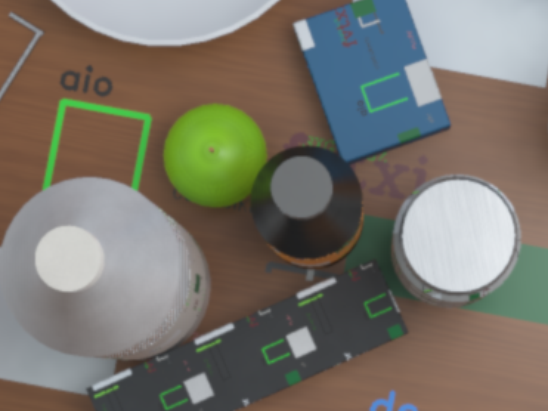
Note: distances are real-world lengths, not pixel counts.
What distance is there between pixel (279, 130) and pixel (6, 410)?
23 cm
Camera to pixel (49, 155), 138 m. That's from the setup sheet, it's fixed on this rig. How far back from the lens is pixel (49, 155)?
Roughly 138 cm. The 138 m figure must have the wrong number or unit.
